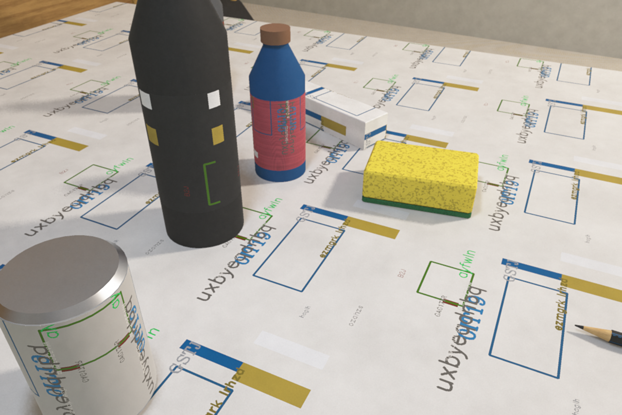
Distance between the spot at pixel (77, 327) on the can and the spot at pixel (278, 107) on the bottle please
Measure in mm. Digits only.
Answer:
316
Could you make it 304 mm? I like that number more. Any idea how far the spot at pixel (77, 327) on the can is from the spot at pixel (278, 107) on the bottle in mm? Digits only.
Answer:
316
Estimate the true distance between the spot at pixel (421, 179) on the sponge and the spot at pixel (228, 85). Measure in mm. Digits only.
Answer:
210
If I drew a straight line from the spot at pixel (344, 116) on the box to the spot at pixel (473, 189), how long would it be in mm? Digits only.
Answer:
204
